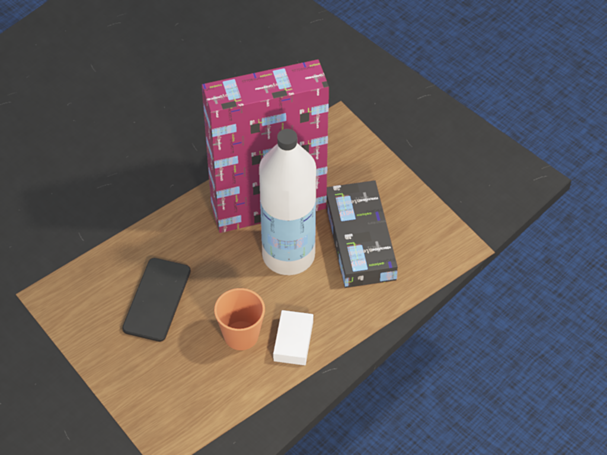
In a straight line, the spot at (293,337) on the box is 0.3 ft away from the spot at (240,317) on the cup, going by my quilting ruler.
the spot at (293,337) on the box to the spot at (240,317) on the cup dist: 0.3 ft
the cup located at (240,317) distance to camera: 7.9 ft
